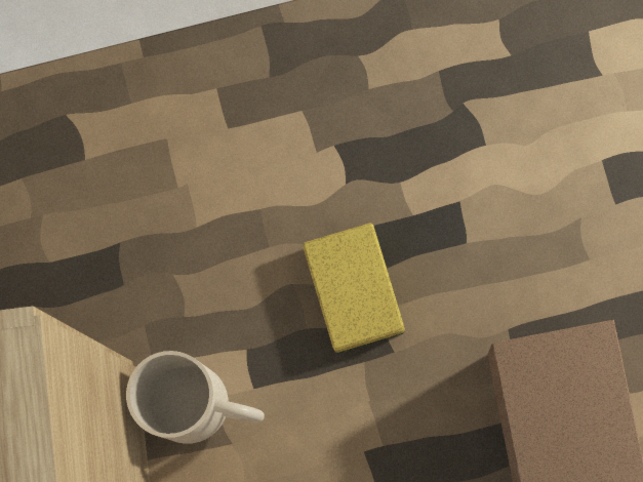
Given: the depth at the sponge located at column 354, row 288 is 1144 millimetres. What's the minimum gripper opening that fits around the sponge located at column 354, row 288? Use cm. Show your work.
Depth ≈ 114.4 cm (your figure)
Edges: (318, 298), (389, 277)
Size in pixels = sqrt((389 - 318)^2 + (298 - 277)^2) = 74 px
Focal length ≈ 1390 px
Physical size = depth * size in pixels / focal length = 114.4 * 74 / 1390 = 6.1 cm
